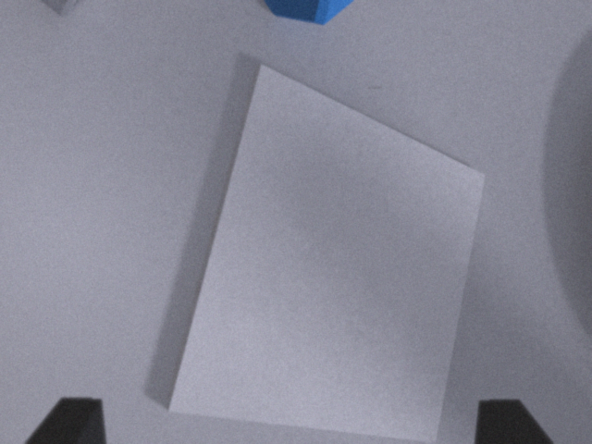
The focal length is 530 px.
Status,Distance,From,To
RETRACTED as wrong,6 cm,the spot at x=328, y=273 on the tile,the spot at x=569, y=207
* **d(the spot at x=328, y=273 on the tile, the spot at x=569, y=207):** 13 cm
